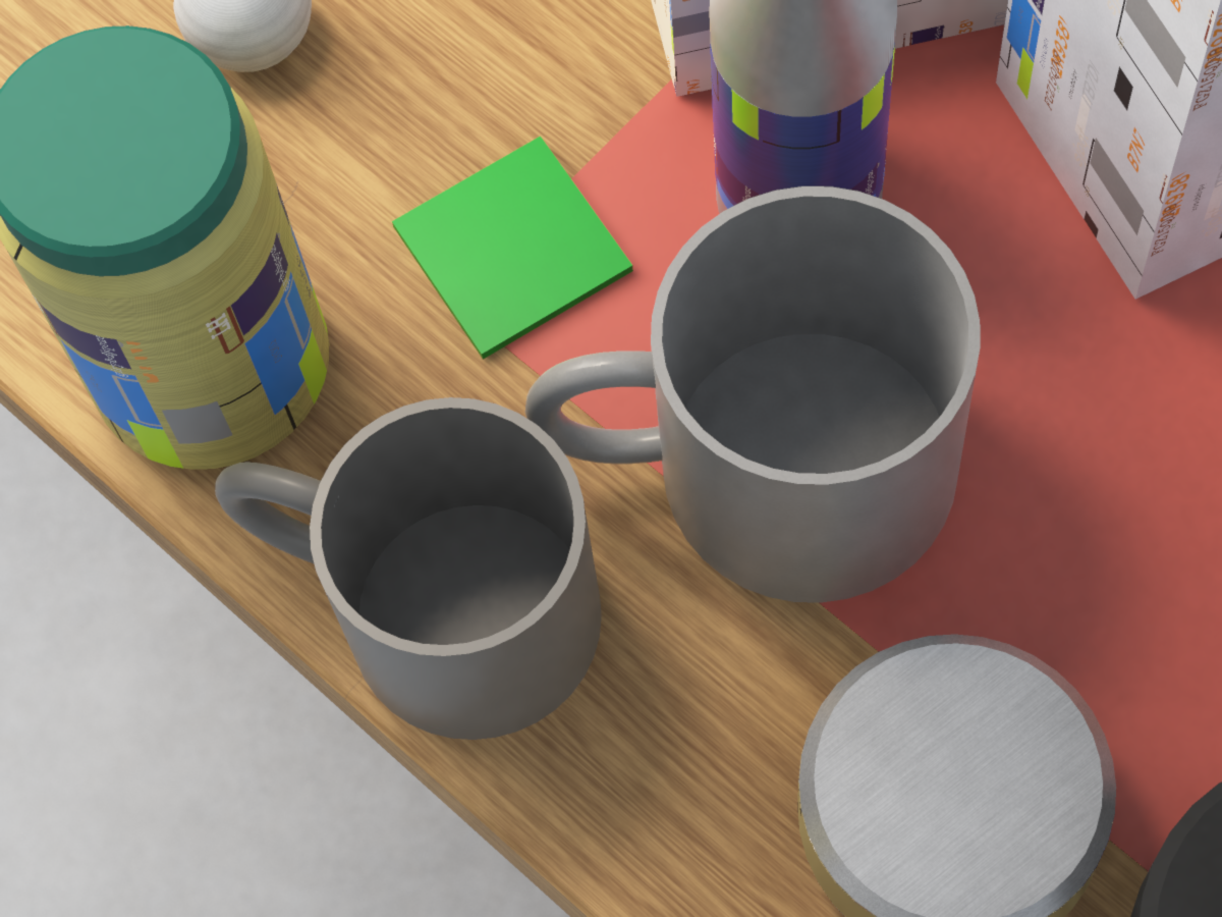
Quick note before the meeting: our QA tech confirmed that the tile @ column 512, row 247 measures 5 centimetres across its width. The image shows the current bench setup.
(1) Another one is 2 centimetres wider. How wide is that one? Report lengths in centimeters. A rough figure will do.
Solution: 7 centimetres
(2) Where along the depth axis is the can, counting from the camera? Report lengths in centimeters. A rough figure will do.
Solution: 68 centimetres
